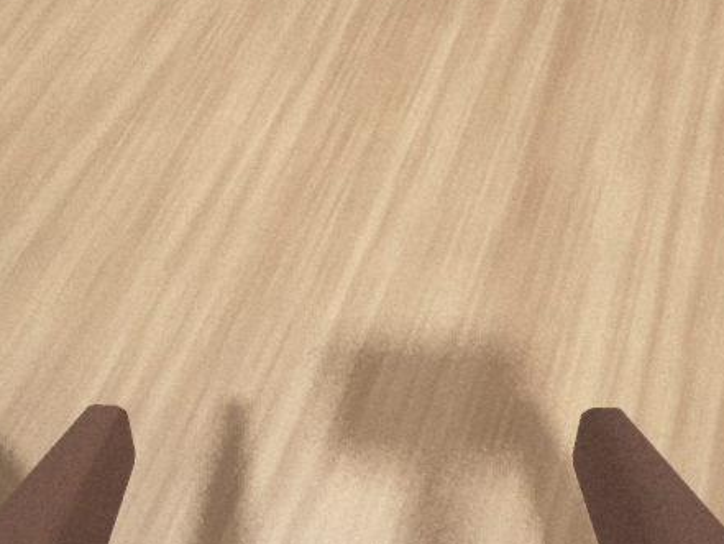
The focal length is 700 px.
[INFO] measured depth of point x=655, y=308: 24.8 centimeters
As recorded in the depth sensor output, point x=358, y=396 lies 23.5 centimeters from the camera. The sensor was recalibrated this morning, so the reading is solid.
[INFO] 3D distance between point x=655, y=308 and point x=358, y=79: 14.6 centimeters
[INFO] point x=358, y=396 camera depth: 23.5 centimeters
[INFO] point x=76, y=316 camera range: 24.7 centimeters
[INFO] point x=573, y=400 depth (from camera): 23.5 centimeters
